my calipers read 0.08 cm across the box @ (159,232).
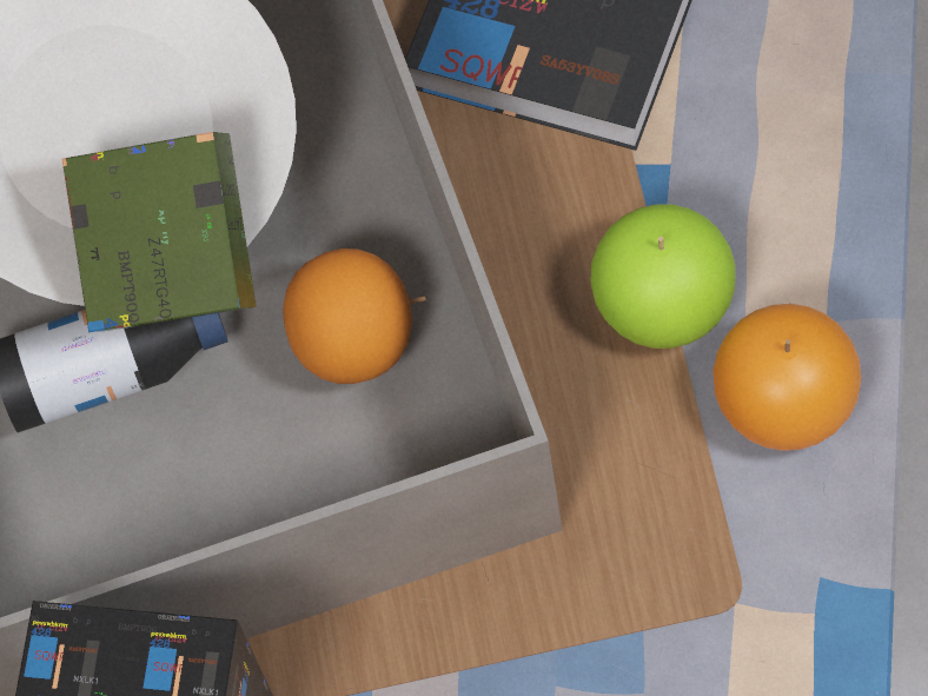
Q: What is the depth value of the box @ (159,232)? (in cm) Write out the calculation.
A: 0.08 cm can't be right, so I'll go by the picture.
Actual size ≈ 8.1 cm
Edges: (76, 244), (241, 218)
Apparent size = √((241 − 76)² + (244 − 218)²) = 167 px
Focal length ≈ 3140 px
Depth = focal length × actual size / apparent size = 3140 × 8.1 / 167 = 152.3 cm
